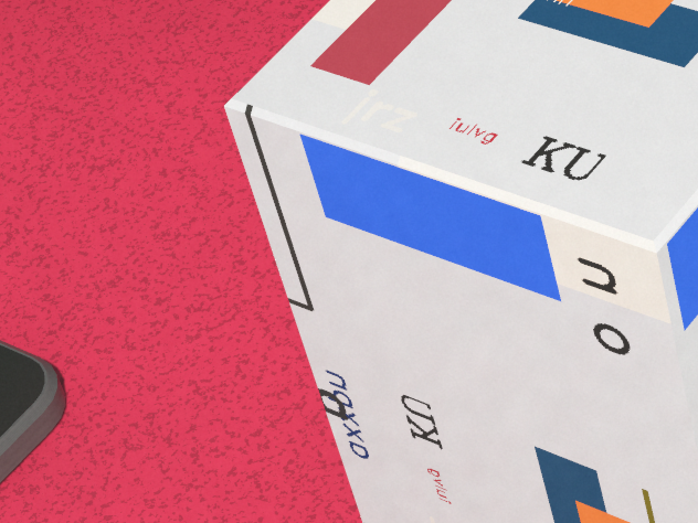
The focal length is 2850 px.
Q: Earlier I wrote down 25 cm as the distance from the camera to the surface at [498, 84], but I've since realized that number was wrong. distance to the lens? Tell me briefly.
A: 33 cm from the camera.
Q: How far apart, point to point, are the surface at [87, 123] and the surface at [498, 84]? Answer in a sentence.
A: It comes to 27.5 cm.
